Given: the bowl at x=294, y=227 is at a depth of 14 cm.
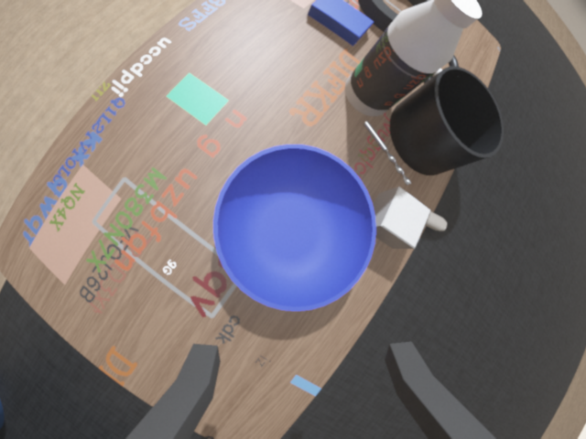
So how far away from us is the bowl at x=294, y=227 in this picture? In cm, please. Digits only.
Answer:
14
